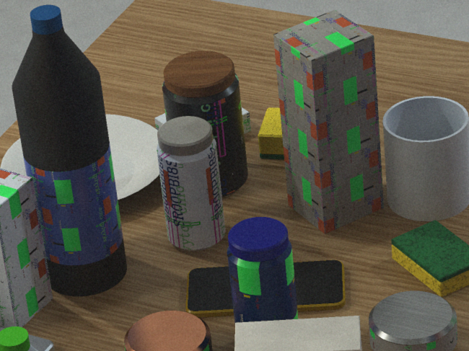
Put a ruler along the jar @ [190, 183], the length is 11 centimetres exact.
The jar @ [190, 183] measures 5 centimetres across.
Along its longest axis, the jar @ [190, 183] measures 11 centimetres.
